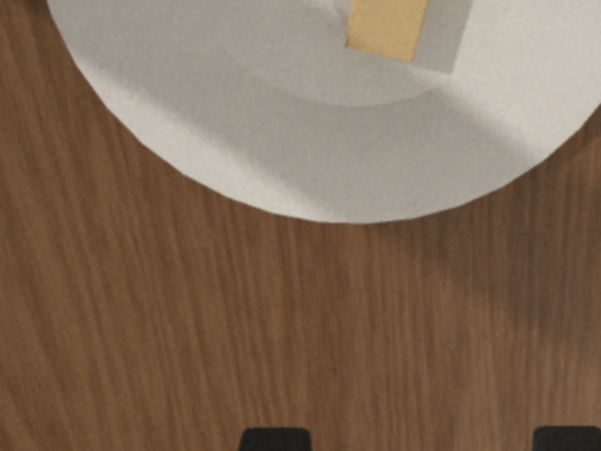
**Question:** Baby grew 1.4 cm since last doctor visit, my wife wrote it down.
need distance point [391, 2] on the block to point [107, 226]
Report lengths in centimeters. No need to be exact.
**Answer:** ~16 cm

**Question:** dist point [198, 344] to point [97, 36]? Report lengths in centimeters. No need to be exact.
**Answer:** ~16 cm

